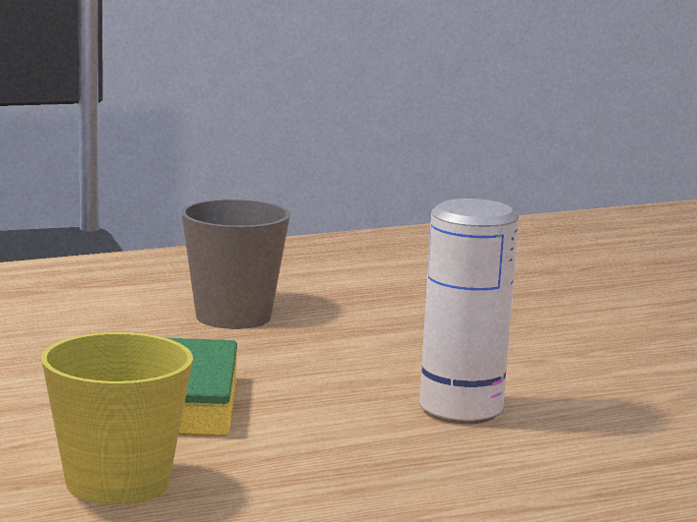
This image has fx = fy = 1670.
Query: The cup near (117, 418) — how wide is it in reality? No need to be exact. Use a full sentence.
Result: Measured across, the cup near (117, 418) comes to 7 centimetres.
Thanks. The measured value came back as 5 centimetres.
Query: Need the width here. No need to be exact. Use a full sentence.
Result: The width across the cup near (117, 418) works out to 5 centimetres.
